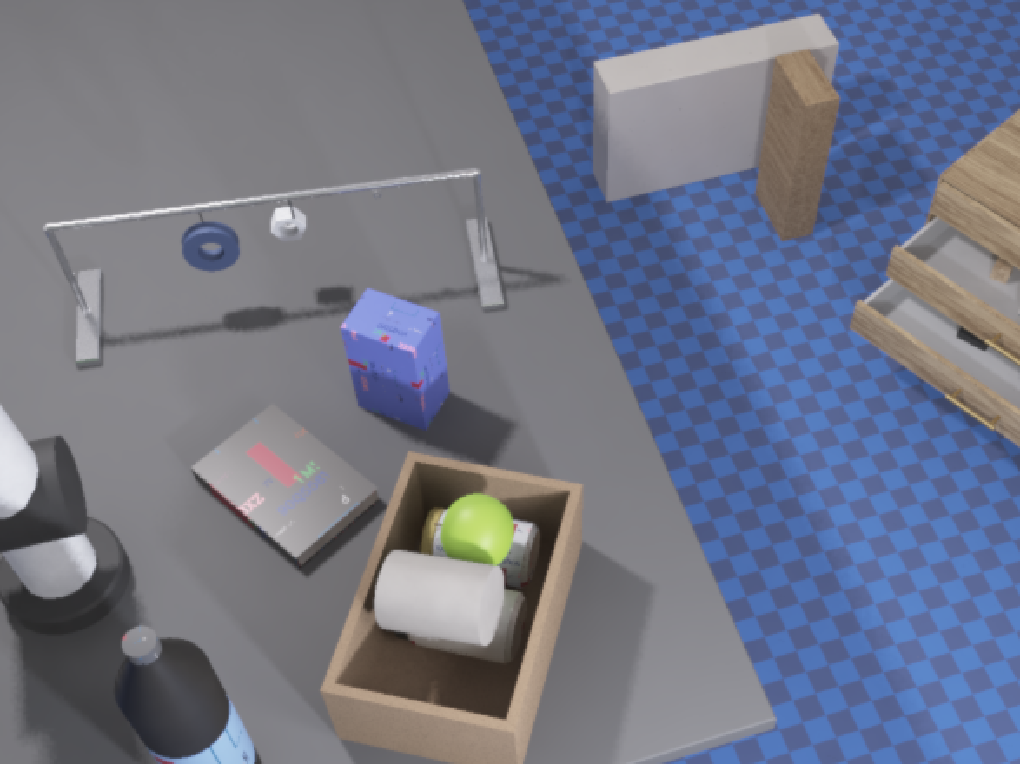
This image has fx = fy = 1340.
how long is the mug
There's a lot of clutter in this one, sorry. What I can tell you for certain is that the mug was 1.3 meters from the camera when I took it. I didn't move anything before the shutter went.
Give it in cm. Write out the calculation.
Distance ≈ 130.0 cm (given)
Edges: (378, 587), (501, 607)
Span in pixels = √((501 - 378)² + (607 - 587)²) = 125 px
Physical span = distance × span in pixels / focal length = 130.0 × 125 / 1340 = 12.1 cm
